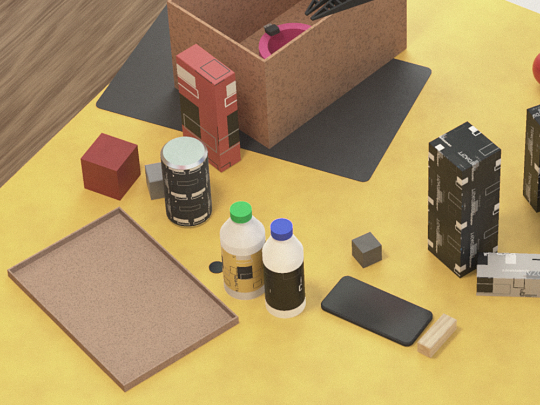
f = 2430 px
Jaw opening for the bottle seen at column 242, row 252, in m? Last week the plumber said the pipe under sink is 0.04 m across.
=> 0.06 m.
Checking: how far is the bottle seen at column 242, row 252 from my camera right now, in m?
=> 3.29 m.
